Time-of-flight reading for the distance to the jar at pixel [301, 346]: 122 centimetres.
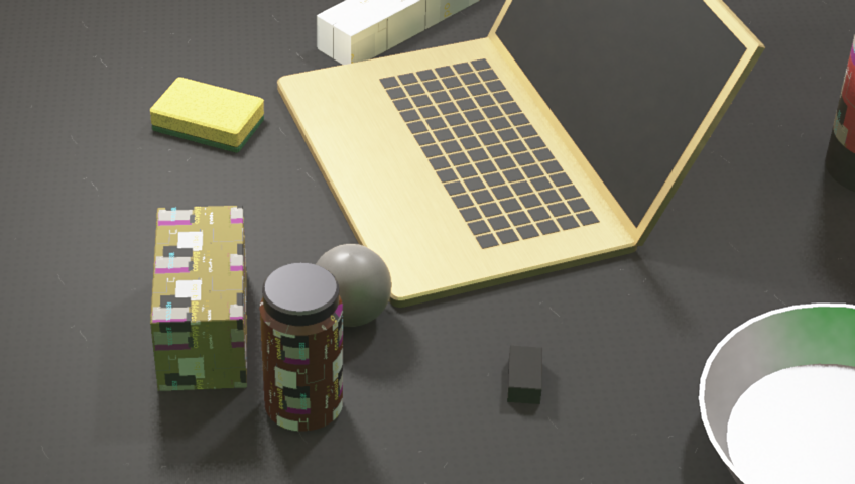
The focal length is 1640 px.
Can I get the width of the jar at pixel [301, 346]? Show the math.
Depth ~ 122.0 cm (from the question)
Opposite edges: (262, 347), (342, 347)
Size in the image = 342 - 262 = 80 px
Actual size = depth * size in the image / focal length = 122.0 * 80 / 1640 = 6.0 cm
